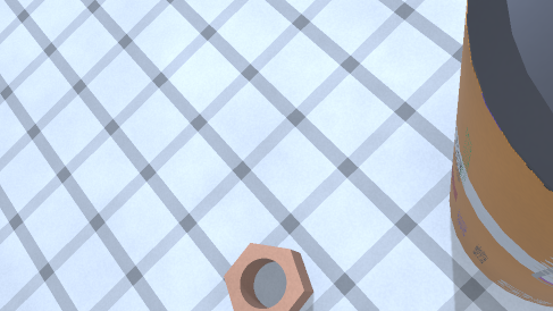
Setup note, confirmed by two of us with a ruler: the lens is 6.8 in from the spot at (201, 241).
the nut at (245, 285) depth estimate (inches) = 6.1
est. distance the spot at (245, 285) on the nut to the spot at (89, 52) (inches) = 4.9
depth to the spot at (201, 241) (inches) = 6.8
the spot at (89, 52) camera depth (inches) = 8.4
